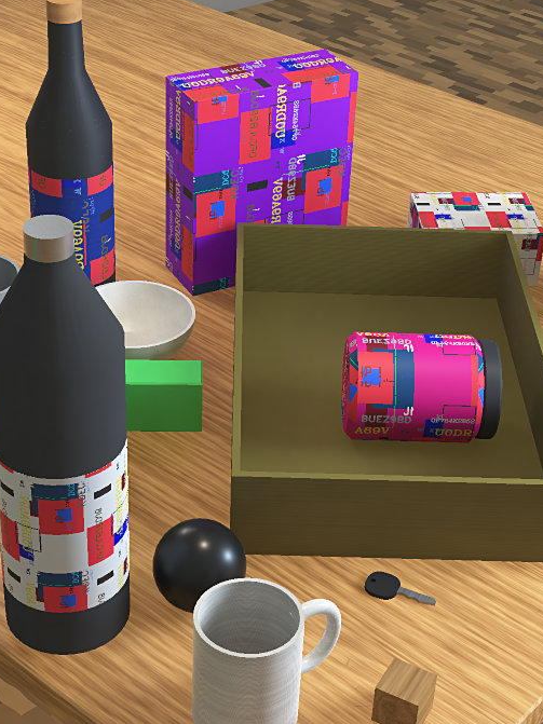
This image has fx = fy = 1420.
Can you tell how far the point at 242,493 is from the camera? approx. 103.4 centimeters
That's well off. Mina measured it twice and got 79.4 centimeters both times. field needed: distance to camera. 79.4 centimeters
